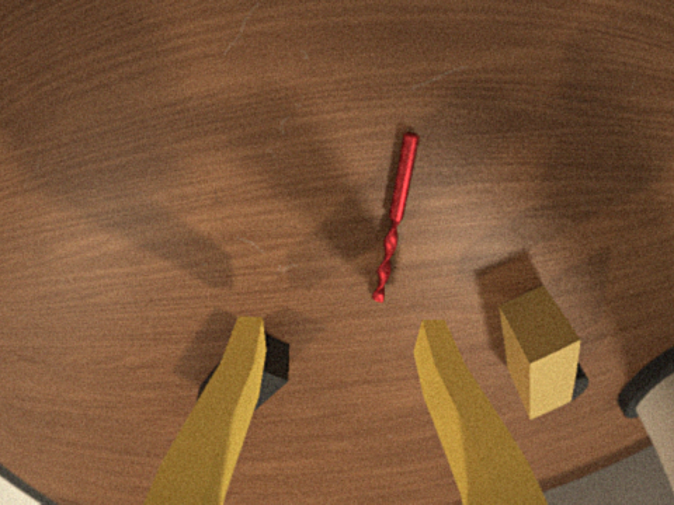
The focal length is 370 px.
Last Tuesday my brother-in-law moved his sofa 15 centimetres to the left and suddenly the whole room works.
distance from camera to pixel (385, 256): 15.3 centimetres
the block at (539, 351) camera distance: 15 centimetres
